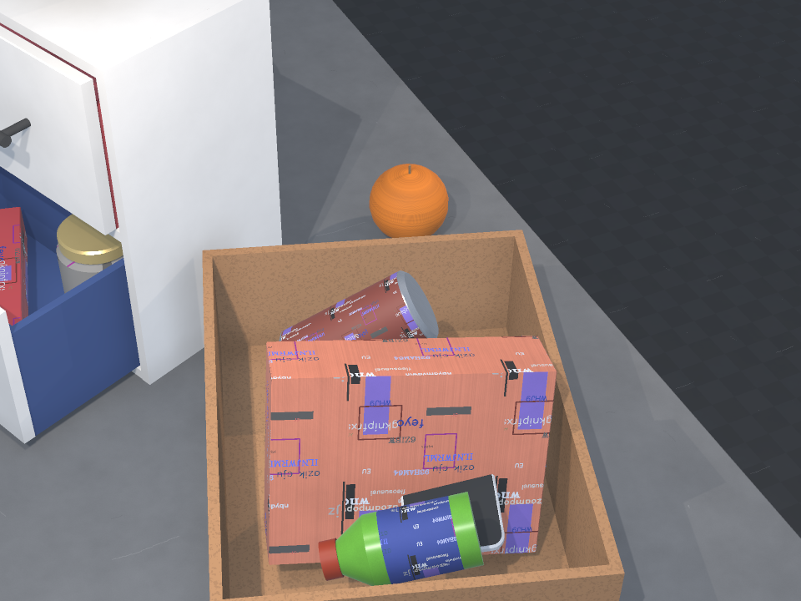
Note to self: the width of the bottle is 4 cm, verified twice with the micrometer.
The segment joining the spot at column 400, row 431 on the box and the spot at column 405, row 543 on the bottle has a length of 7 cm.
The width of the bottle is 4 cm.
